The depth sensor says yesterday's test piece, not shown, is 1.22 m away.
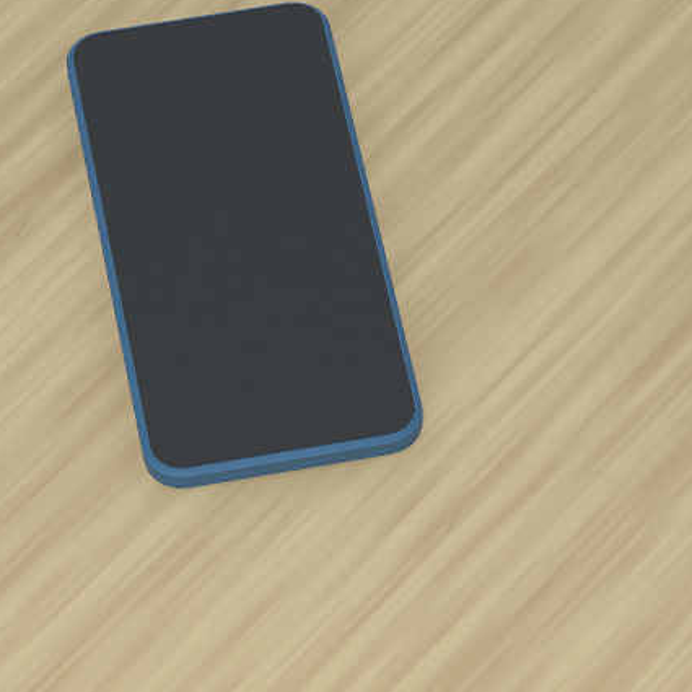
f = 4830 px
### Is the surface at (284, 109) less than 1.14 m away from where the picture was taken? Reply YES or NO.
NO

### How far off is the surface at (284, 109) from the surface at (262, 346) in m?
around 0.08 m

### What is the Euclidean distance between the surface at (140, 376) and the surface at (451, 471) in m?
around 0.09 m

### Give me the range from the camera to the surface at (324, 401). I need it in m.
around 1.29 m

